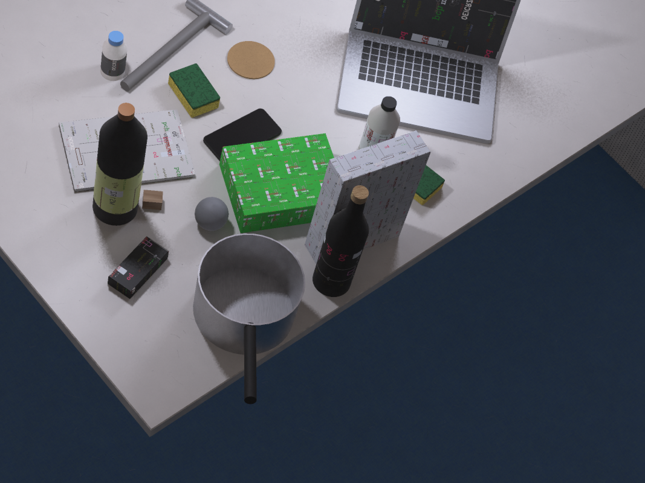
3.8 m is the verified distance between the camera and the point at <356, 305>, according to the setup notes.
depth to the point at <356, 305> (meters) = 3.8
